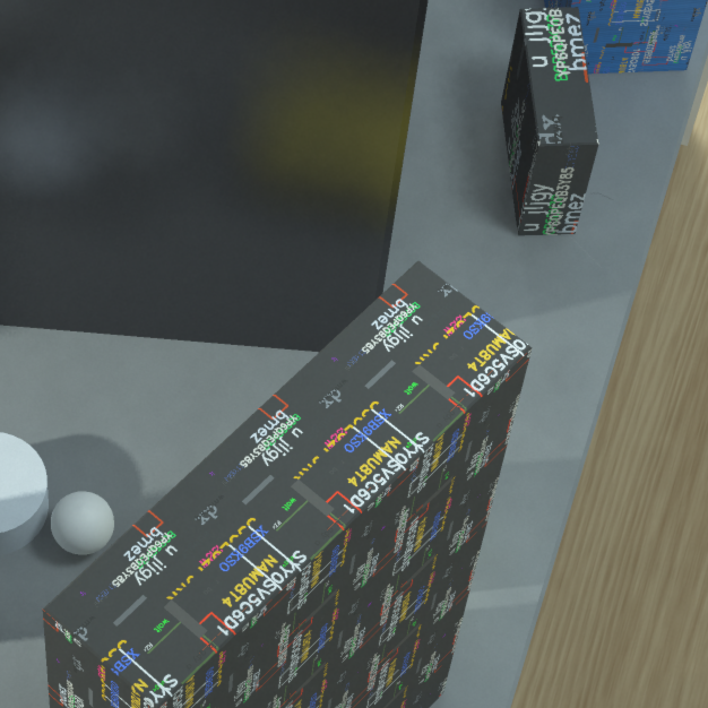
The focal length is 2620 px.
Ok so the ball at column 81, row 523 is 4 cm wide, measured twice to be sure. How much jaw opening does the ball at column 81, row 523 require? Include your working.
Real size = 4.0 cm (from the question)
Answer: 4.0 cm
